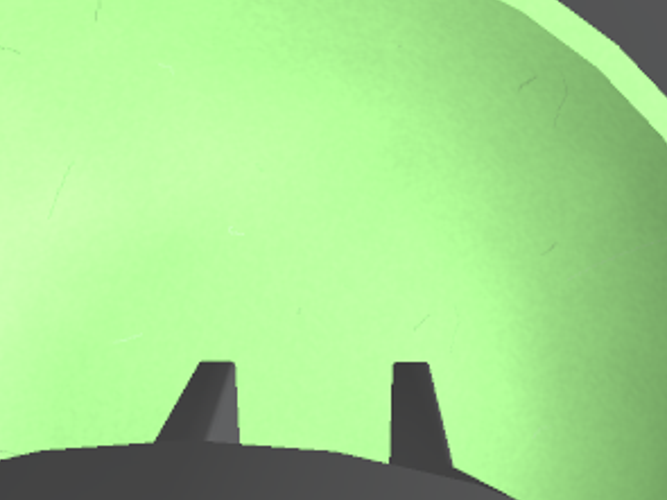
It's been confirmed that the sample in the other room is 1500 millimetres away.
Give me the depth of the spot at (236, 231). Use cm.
13 cm
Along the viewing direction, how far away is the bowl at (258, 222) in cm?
13 cm
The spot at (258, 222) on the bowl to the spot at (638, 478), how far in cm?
5.2 cm
